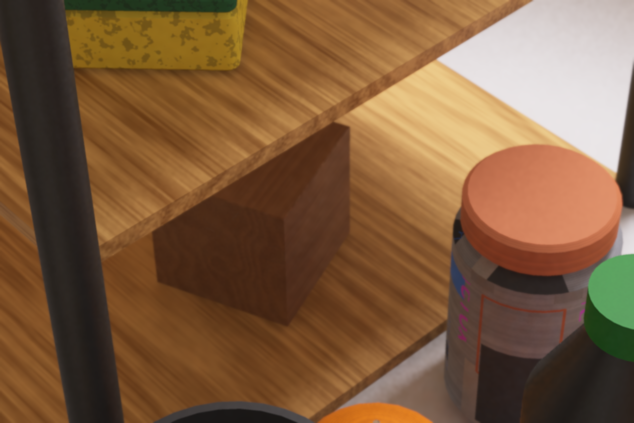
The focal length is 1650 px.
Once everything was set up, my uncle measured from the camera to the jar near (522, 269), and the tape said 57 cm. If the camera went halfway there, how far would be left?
28.5 cm

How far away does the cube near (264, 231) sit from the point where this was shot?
63.6 cm

